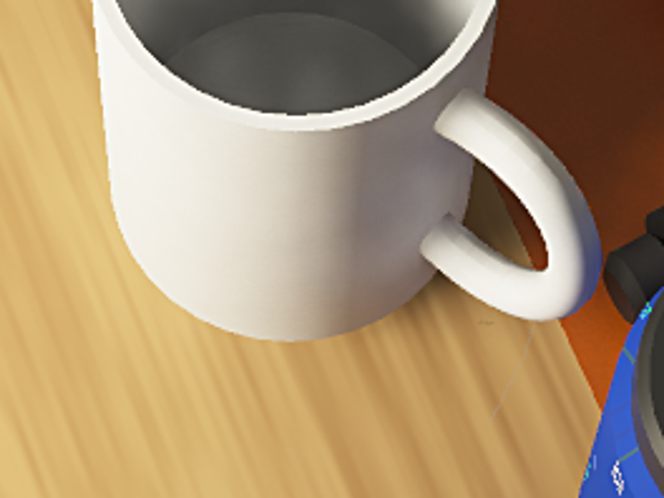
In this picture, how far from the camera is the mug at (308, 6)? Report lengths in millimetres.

755

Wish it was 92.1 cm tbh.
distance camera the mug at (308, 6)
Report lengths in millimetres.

755

